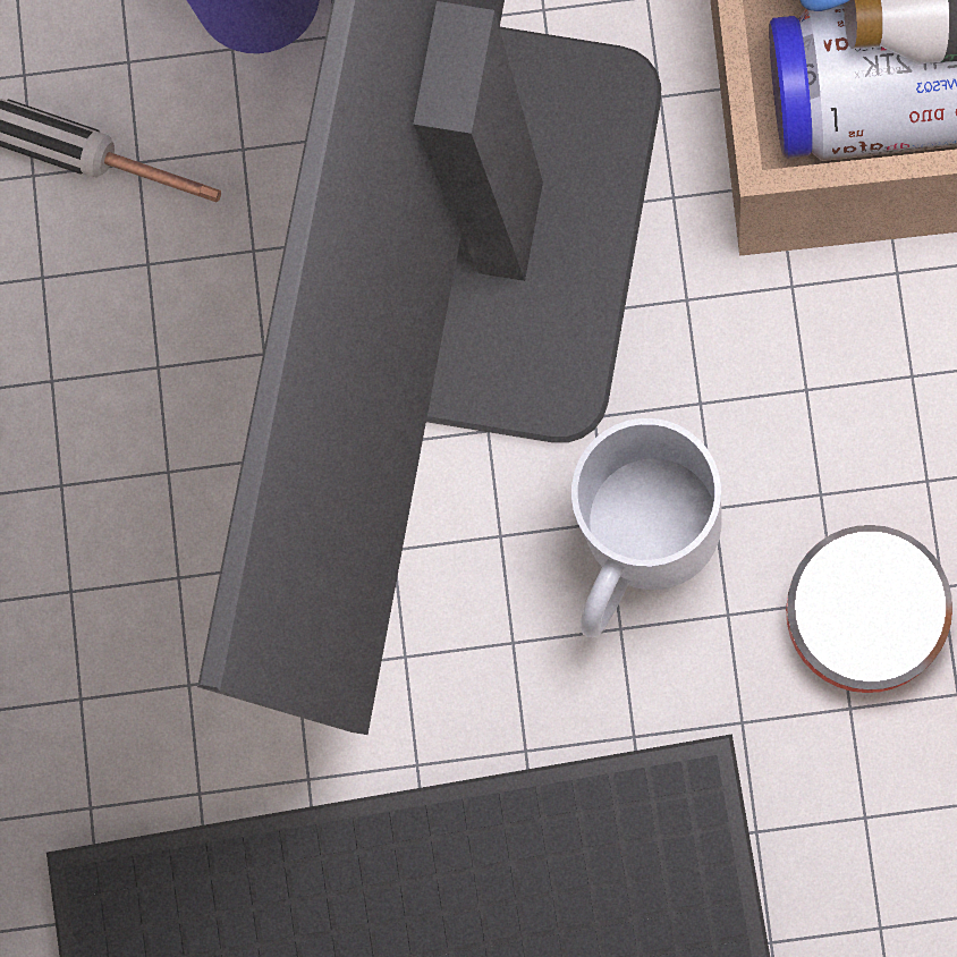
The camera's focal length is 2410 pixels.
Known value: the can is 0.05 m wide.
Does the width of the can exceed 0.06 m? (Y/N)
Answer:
N
